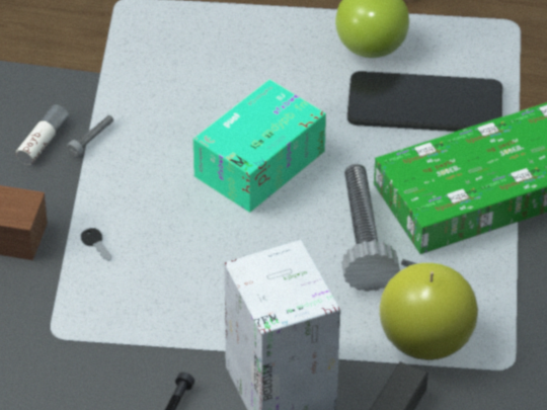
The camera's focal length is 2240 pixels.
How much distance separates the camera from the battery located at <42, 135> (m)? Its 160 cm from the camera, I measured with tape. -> 1.6 m
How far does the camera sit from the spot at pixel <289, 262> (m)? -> Approx. 1.39 m
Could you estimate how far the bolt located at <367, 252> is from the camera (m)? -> Approx. 1.49 m
